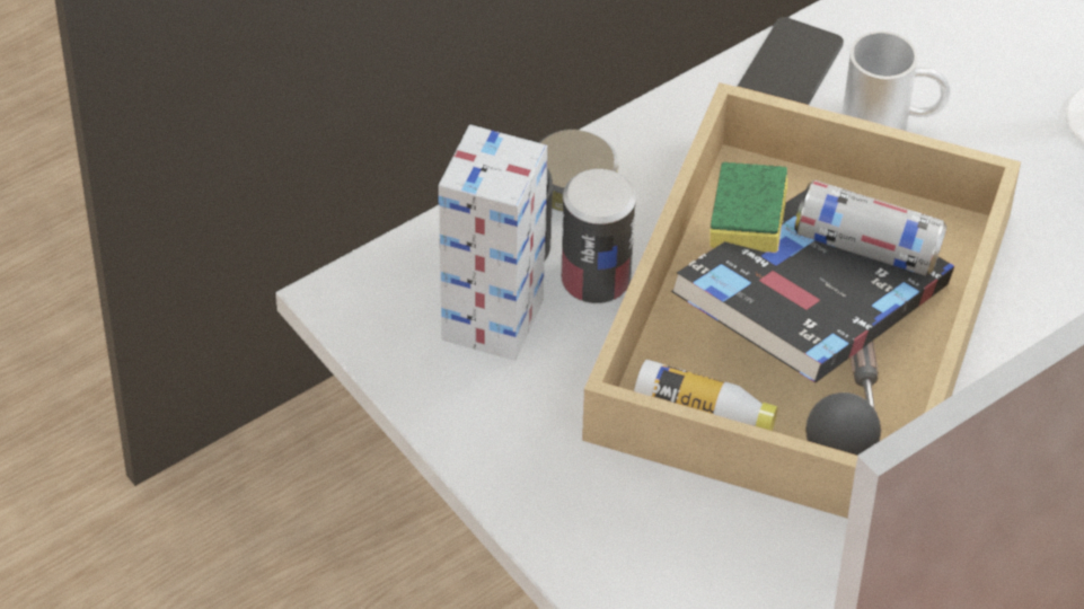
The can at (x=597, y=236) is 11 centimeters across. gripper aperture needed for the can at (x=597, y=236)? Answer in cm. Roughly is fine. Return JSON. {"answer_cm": 11}
